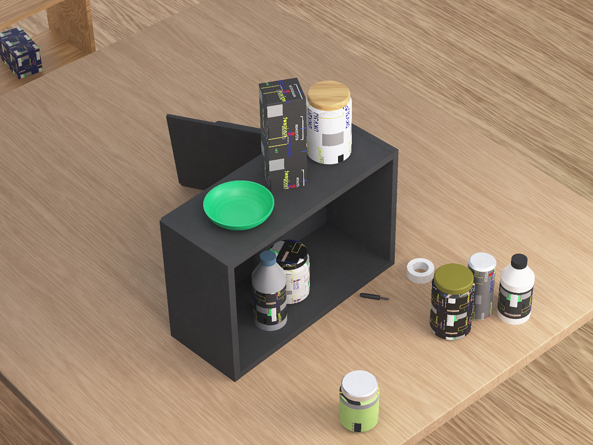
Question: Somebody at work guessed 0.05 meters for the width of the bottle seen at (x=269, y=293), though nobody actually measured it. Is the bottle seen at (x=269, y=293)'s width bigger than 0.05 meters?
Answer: yes

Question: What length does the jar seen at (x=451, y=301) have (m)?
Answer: 0.15 meters

